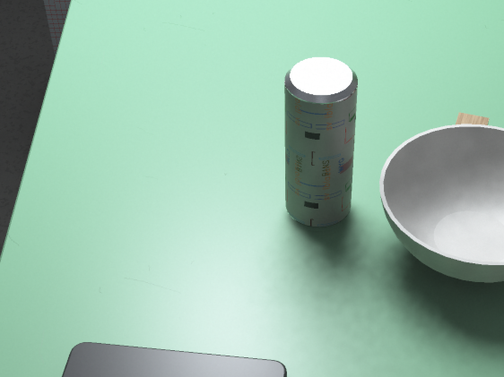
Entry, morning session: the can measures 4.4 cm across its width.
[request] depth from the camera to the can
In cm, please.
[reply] 62.2
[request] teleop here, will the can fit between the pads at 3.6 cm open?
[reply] no
